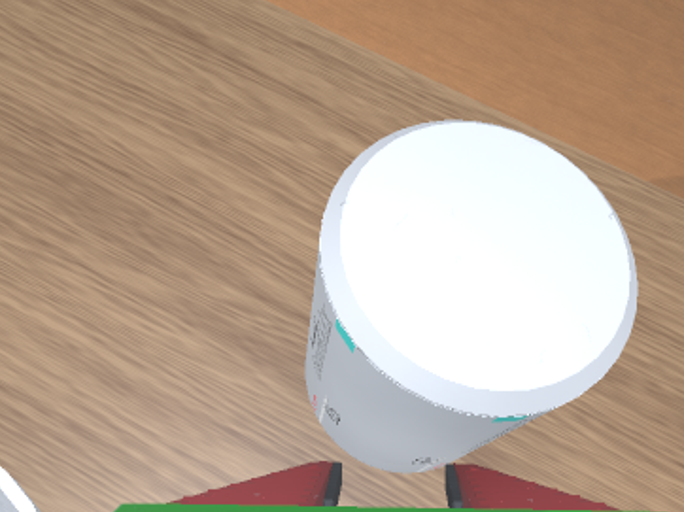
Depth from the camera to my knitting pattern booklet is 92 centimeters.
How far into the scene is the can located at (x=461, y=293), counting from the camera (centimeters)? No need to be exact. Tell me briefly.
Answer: 12 centimeters.
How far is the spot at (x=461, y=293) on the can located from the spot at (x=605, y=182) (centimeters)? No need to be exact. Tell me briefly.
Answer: Roughly 19 centimeters.
